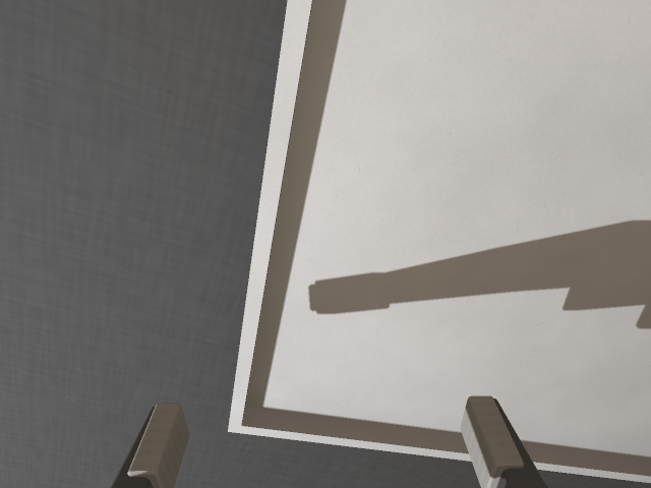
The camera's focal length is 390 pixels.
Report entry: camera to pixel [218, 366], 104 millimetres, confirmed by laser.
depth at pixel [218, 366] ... 104 millimetres
